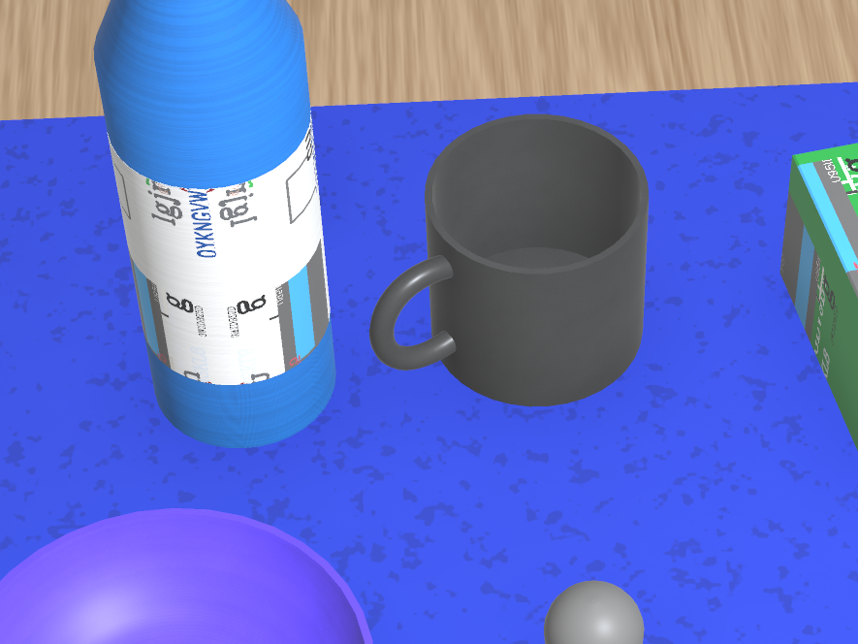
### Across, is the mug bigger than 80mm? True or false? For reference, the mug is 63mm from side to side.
False.

